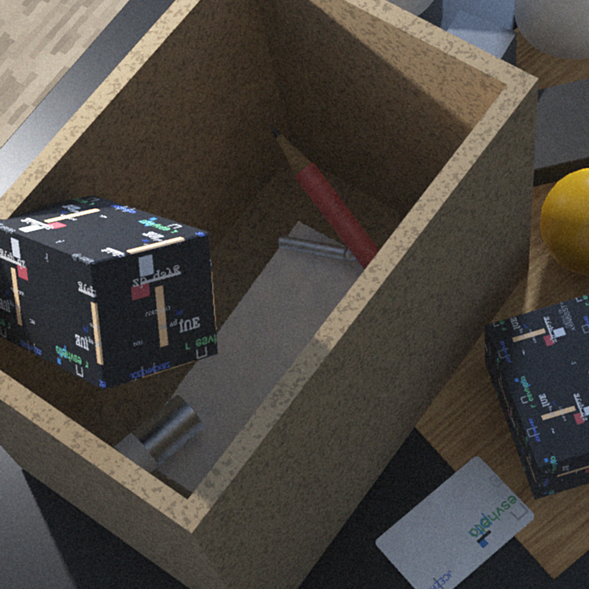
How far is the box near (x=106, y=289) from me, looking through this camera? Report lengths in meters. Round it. 0.67 m
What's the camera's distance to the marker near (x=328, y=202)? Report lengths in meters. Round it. 0.88 m
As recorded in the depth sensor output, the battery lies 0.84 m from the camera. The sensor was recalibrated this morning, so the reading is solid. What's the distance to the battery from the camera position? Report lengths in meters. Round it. 0.84 m
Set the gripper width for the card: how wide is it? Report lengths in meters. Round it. 0.05 m
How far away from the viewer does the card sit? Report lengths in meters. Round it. 0.87 m
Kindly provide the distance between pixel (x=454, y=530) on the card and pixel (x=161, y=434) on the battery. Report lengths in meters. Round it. 0.19 m
